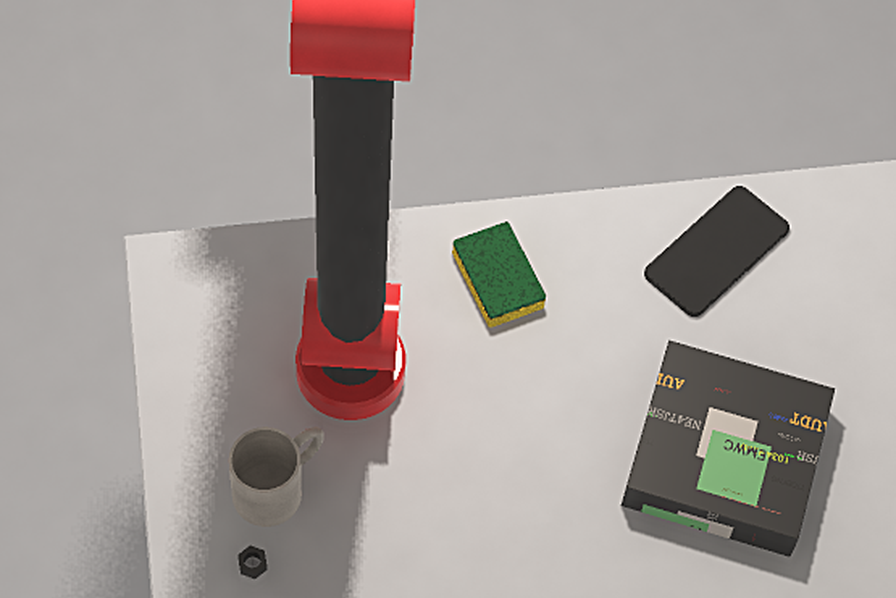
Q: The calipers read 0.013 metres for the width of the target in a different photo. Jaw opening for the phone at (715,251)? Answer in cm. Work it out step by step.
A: Depth ≈ 232.1 cm
Opposite edges: (693, 225), (740, 276)
Span in pixels = sqrt((740 - 693)^2 + (276 - 225)^2) = 69 px
Focal length ≈ 2240 px
Physical span = depth * span in pixels / focal length = 232.1 * 69 / 2240 = 7.1 cm
